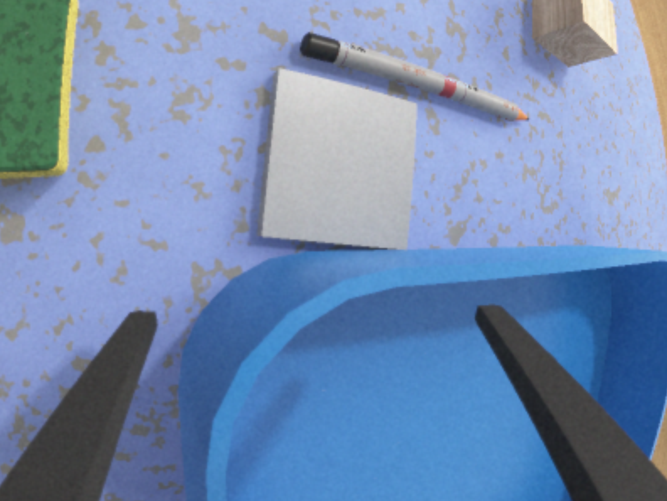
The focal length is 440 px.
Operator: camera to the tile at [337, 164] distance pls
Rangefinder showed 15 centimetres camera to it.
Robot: The answer is 15 centimetres.
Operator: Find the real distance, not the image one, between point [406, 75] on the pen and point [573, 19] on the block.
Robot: Straight line: 11 centimetres.
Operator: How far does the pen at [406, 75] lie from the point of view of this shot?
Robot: 15.8 centimetres from the camera.
